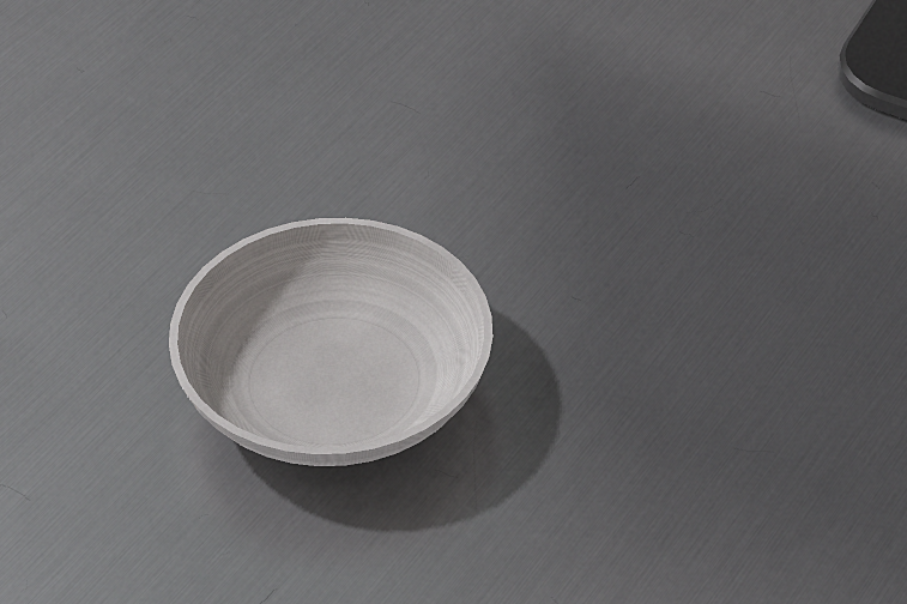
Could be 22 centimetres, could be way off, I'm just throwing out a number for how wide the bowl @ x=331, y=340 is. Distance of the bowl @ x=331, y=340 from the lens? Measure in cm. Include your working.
Real size ~ 11.2 cm
Edges: (169, 342), (491, 342)
Size in pixels = 491 - 169 = 322 px
Focal length ~ 2280 px
Depth = focal length * real size / size in pixels = 2280 * 11.2 / 322 = 79.3 cm
